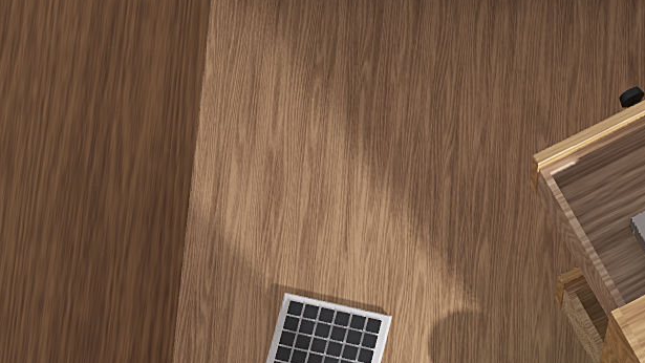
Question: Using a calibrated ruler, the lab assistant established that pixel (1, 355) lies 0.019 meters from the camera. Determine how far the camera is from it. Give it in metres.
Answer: It looks closer to 3.25 meters, so I'd double-check that 0.019 meters.

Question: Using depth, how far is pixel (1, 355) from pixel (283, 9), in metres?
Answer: ~0.83 meters.

